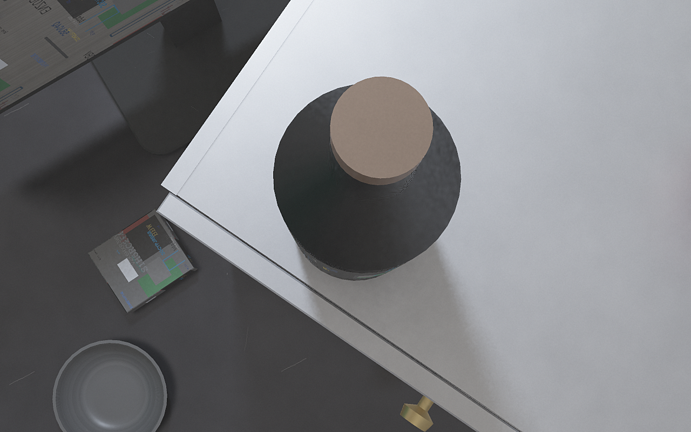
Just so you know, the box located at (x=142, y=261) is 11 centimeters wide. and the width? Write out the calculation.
Physical span = 11.0 cm (your figure)
There's nothing to calculate: the width is 11.0 cm.
